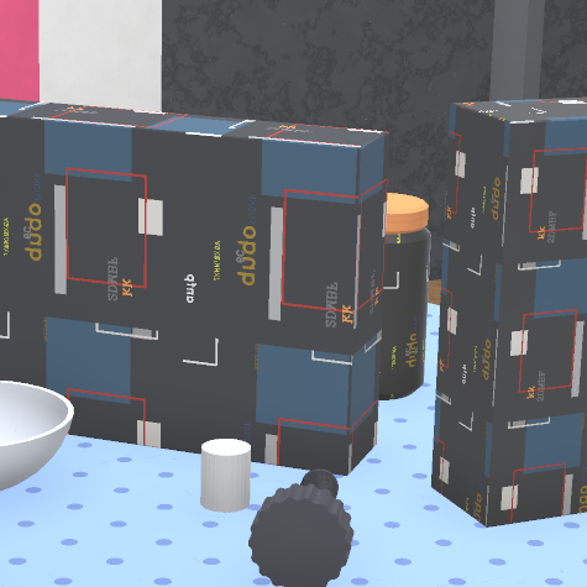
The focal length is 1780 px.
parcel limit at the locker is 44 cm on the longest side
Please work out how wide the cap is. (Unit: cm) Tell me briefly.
Roughly 2.6 cm.
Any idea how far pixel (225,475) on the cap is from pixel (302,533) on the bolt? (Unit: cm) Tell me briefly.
Looks like 10.5 cm.
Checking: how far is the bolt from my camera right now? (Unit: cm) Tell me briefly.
83.4 cm from the camera.
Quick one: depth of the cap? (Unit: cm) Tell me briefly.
Depth: 92.9 cm.
